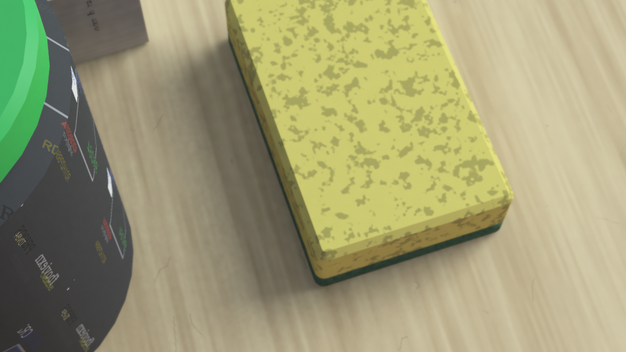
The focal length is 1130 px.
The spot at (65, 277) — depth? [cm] 27.5 centimetres
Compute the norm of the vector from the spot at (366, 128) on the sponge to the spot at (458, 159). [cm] 2.9 centimetres
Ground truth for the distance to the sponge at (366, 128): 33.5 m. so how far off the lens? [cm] About 33.5 centimetres, going by the photo. Is 33.5 m a typo?
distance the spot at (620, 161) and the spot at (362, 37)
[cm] 9.1 centimetres
